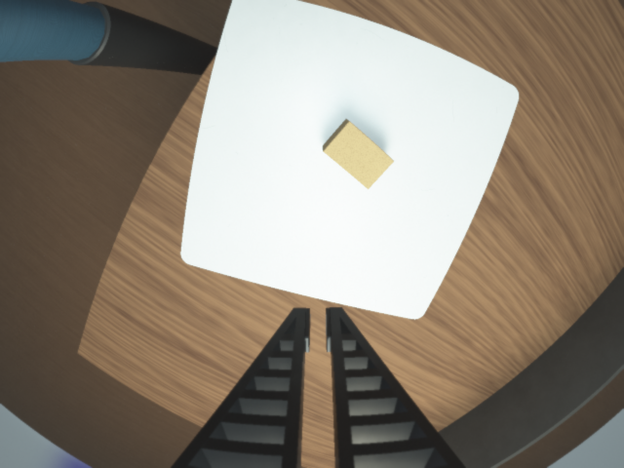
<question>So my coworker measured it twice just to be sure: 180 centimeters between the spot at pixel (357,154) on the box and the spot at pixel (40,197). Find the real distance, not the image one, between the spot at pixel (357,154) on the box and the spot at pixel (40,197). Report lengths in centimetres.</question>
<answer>180</answer>
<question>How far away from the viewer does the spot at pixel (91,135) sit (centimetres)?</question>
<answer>120.3</answer>
